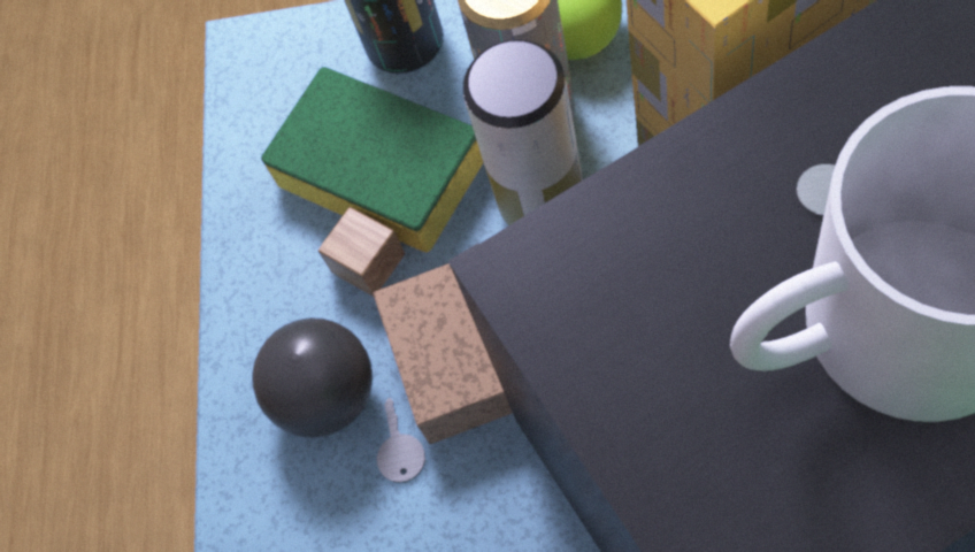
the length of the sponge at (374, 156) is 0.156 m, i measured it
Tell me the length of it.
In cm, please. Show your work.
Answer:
Physical size = 15.6 cm (from the question)
There's nothing to calculate: the length is 15.6 cm.
